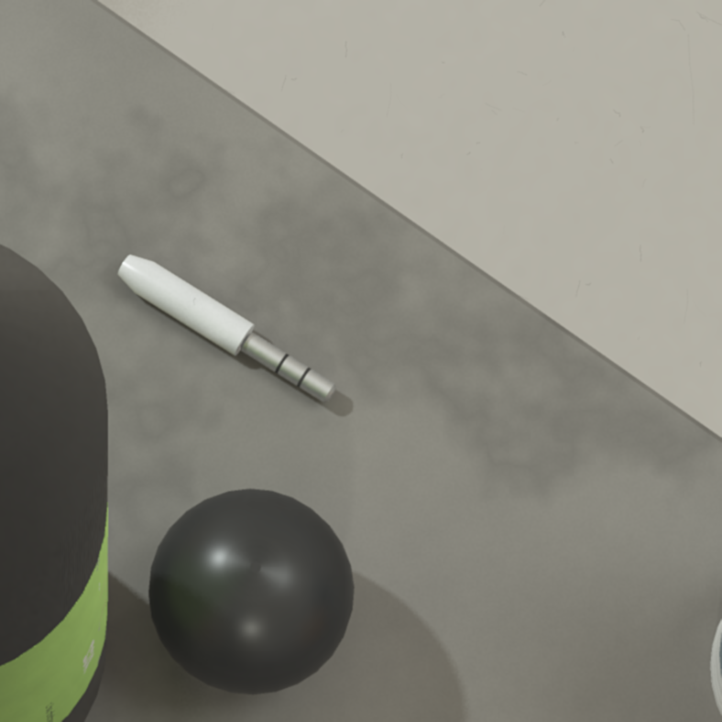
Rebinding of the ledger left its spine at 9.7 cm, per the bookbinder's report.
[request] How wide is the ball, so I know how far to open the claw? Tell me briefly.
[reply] Approximately 5.5 cm.
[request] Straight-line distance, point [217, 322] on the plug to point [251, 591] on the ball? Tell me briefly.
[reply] About 10.1 cm apart.
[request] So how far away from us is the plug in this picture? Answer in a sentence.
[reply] The camera is 97.8 cm from the plug.
